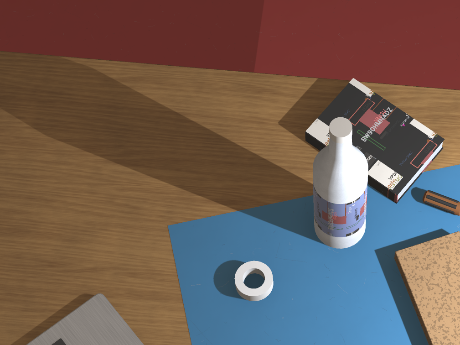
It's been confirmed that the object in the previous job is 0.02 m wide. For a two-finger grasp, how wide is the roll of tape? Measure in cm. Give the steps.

Distance ≈ 218.4 cm
Endpoints: (235, 281), (272, 281)
Apparent span = 272 − 235 = 37 px
Focal length ≈ 1520 px
Actual span = distance × apparent span / focal length = 218.4 × 37 / 1520 = 5.3 cm
